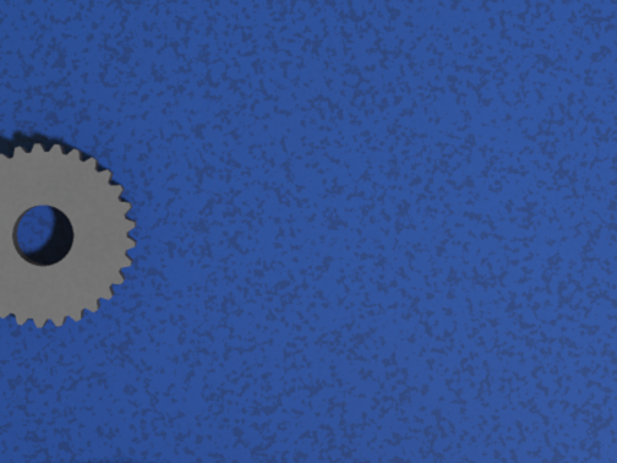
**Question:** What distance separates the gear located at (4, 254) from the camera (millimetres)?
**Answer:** 600

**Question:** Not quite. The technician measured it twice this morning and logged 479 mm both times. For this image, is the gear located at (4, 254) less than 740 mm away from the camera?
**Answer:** Yes

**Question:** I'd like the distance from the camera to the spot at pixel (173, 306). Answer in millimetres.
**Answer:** 491

